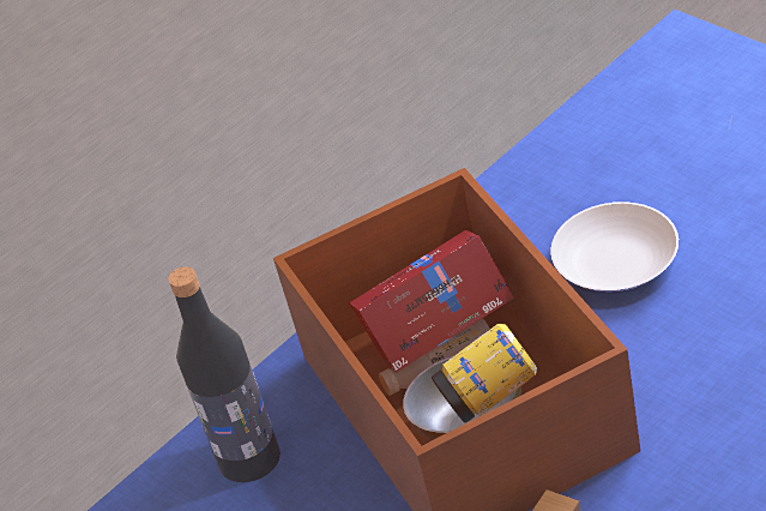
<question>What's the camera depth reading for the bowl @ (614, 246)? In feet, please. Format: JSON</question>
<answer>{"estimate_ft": 7.8}</answer>
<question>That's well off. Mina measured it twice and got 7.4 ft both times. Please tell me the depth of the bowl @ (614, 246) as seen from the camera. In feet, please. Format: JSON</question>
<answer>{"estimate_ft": 7.4}</answer>
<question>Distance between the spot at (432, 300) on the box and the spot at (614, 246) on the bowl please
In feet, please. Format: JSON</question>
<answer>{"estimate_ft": 1}</answer>
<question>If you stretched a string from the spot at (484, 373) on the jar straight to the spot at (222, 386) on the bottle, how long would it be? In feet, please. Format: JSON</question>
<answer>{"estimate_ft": 0.9}</answer>
